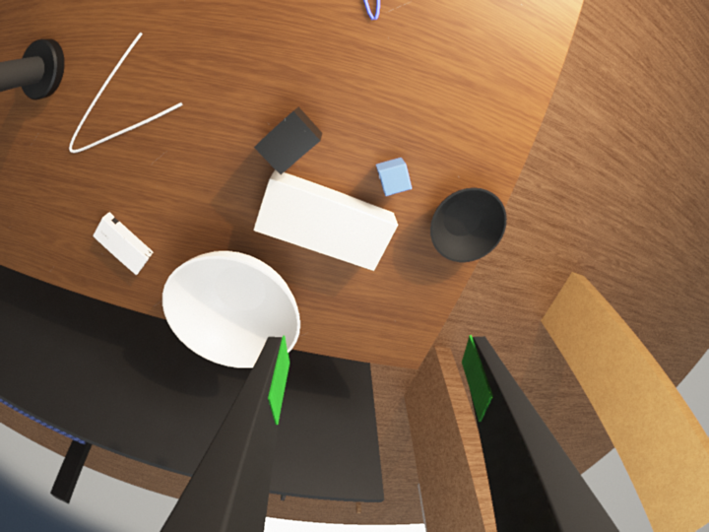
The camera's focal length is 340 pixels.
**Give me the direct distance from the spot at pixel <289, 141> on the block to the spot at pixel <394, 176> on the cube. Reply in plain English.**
approx 0.127 m

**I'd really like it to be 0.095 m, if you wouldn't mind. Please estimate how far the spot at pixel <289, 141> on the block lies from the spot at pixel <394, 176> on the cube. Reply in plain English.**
About 0.127 m.

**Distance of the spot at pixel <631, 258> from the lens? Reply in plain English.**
About 1.586 m from the camera.

